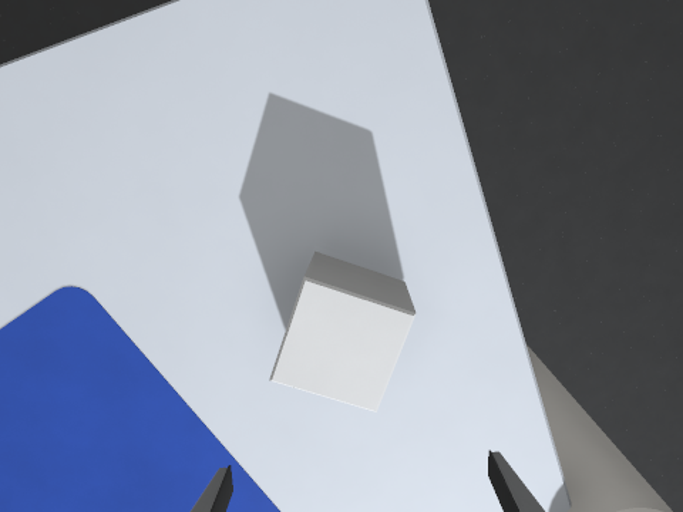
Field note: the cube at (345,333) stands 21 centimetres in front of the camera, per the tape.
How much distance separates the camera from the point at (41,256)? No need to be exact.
27 centimetres

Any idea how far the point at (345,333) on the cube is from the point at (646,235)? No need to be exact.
123 centimetres

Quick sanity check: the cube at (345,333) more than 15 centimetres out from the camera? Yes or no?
Yes

